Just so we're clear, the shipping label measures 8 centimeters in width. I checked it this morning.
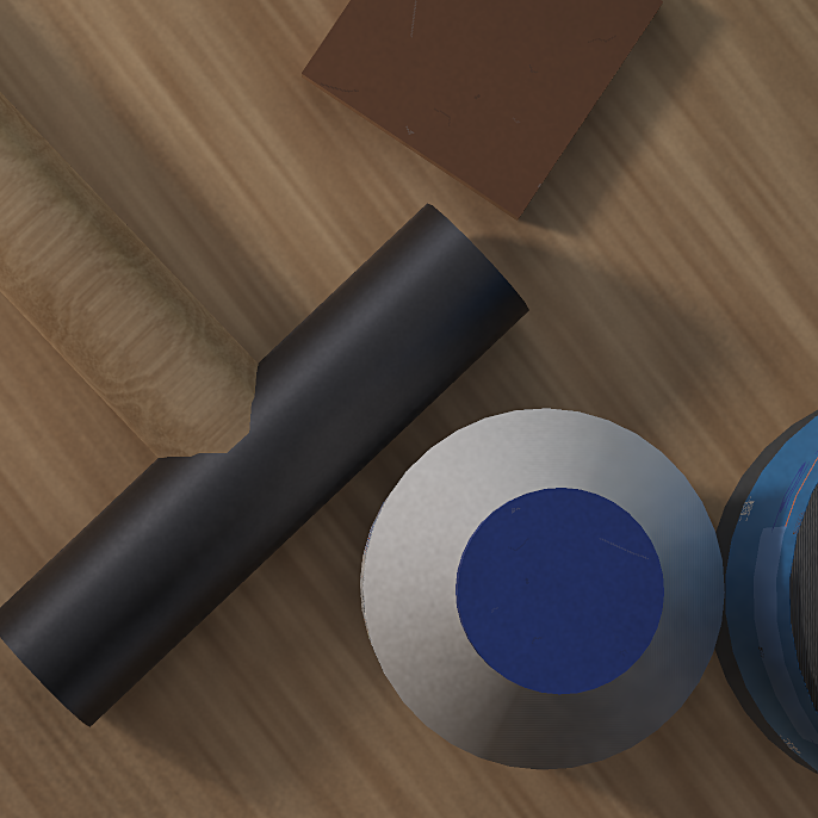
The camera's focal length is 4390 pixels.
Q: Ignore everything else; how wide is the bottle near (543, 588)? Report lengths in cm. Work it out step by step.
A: Depth ~ 68.6 cm
Endpoints: (416, 462), (670, 715)
Apparent size = sqrt((670 - 416)**2 + (715 - 462)**2) = 359 px
Actual size = depth * apparent size / focal length = 68.6 * 359 / 4390 = 5.6 cm
